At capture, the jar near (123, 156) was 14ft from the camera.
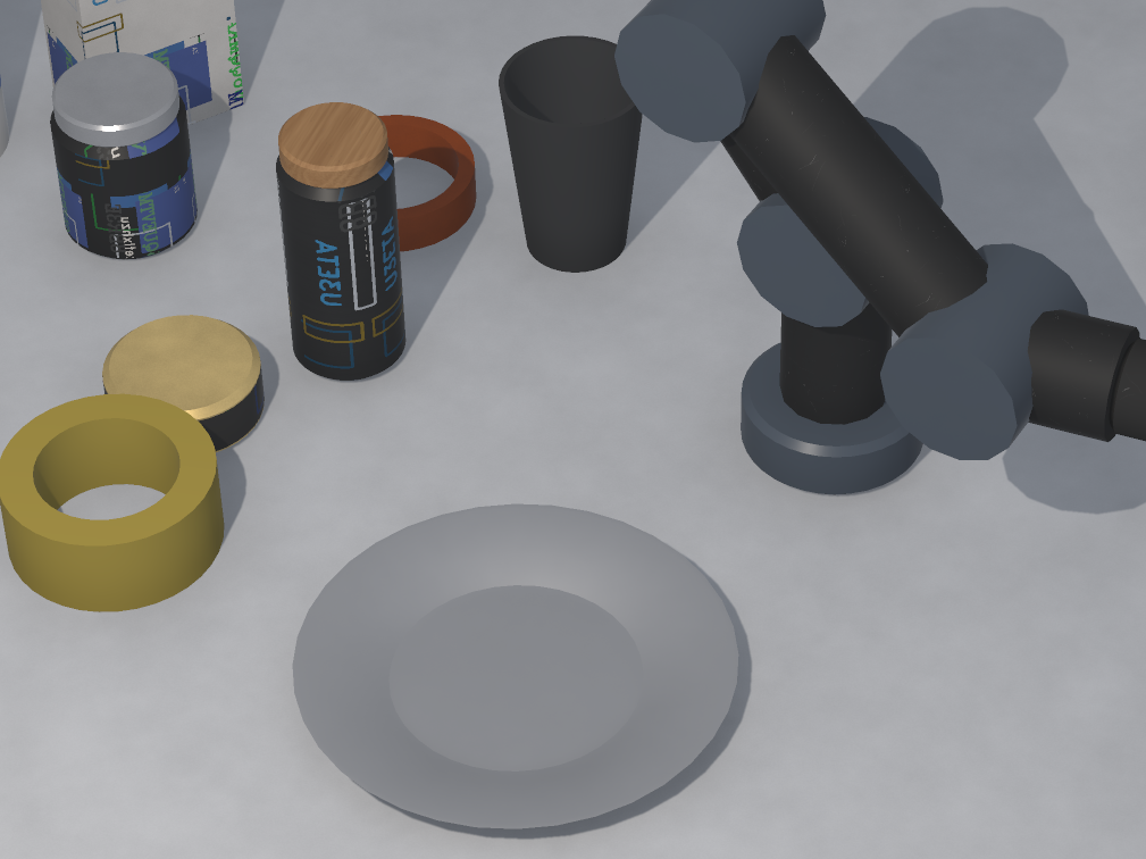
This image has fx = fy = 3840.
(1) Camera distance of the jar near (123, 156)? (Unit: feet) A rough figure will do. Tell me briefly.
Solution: Depth: 14ft.
